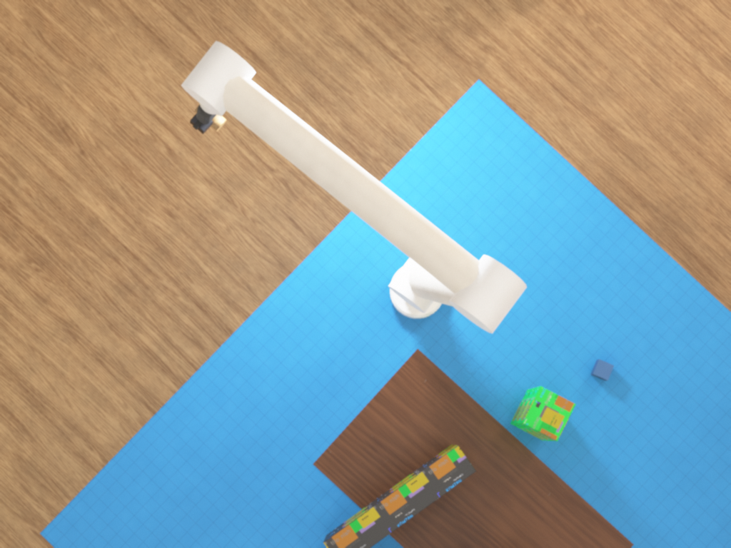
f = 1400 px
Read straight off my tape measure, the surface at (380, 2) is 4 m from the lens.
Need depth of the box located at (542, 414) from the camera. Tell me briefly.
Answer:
The z-distance from the camera to the box located at (542, 414) is 2.74 m.
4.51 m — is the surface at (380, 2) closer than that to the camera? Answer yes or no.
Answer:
Yes
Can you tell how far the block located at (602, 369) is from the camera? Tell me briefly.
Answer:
The camera sees the block located at (602, 369) at a depth of 2.96 m.
